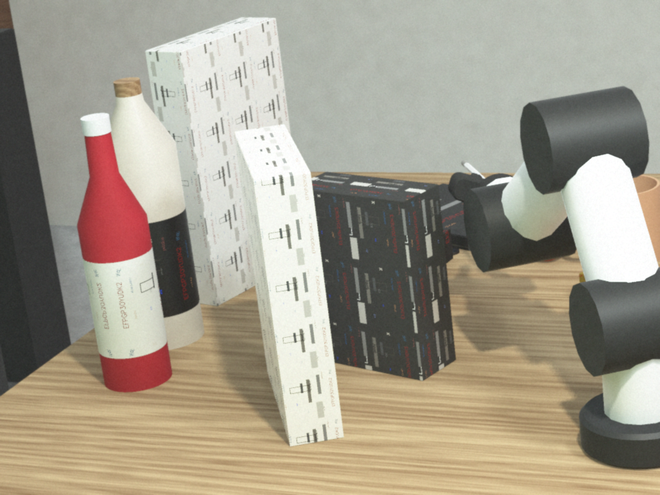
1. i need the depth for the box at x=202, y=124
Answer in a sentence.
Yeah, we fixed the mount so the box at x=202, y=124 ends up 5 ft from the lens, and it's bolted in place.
It's 5 ft away.
